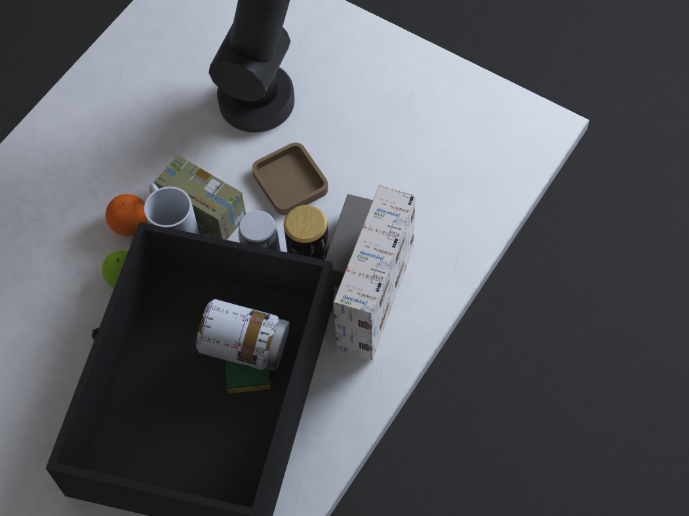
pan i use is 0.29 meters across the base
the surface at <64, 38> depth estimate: 3.41 meters
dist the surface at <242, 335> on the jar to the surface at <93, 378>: 0.22 meters
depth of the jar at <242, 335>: 1.85 meters
